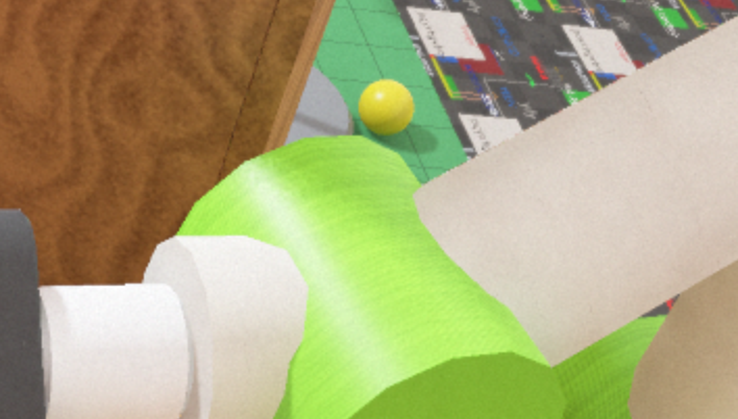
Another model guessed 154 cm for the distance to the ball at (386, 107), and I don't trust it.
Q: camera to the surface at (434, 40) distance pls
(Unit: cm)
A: 295.7 centimeters or so.
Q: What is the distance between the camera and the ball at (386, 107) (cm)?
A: The camera is 137.2 centimeters from the ball at (386, 107).
